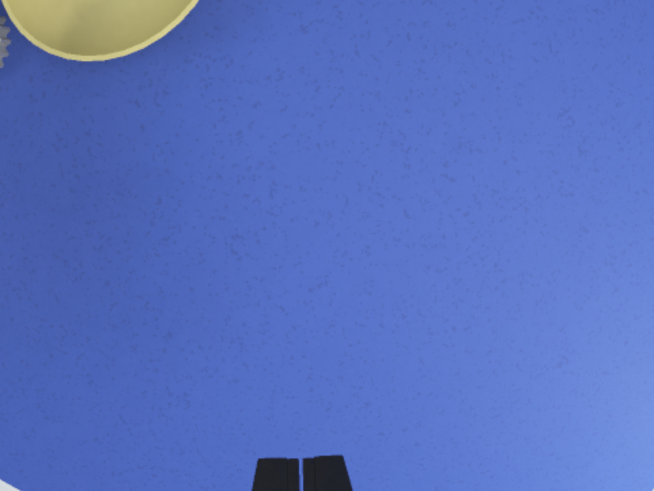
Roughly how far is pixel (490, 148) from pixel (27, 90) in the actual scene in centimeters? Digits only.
30.2
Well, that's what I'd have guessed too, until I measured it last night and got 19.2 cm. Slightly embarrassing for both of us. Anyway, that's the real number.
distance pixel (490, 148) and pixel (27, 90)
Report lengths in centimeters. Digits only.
19.2
